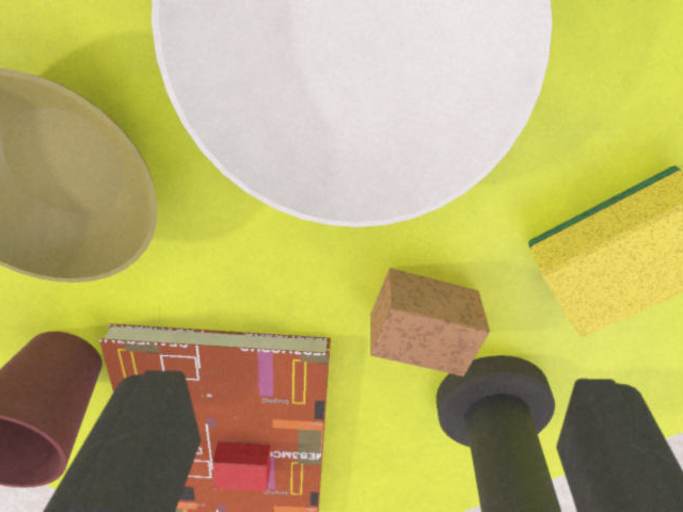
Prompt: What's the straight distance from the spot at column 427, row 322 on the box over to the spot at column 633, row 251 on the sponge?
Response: 12.4 centimetres

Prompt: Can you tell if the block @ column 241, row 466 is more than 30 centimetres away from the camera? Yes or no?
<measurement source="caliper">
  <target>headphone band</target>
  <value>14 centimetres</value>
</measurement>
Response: yes

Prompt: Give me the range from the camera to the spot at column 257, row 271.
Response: 35.2 centimetres

